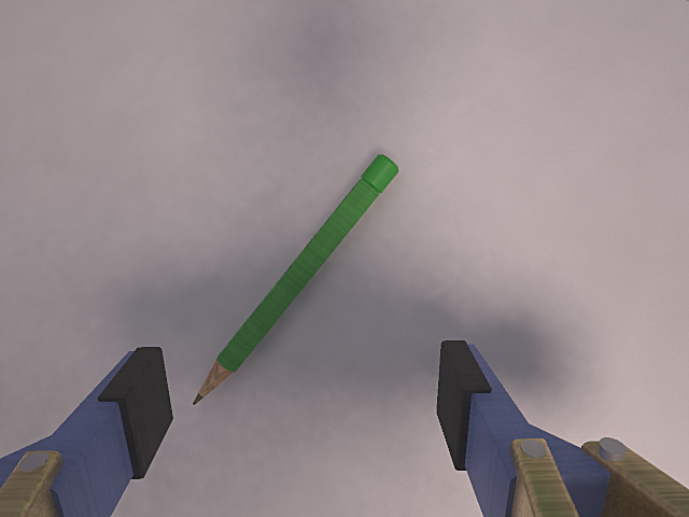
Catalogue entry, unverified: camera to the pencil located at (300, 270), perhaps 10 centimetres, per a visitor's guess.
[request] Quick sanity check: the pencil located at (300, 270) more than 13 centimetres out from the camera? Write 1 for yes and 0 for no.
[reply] 1
